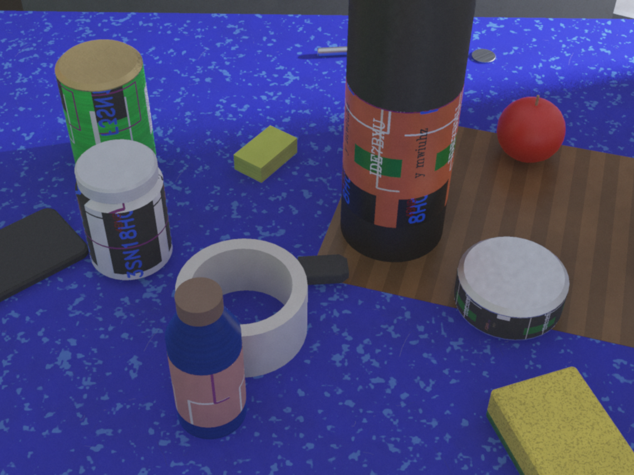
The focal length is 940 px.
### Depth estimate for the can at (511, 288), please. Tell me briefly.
Close to 716 mm.

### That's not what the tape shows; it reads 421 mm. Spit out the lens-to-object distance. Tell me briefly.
421 mm, going by the figure you gave.

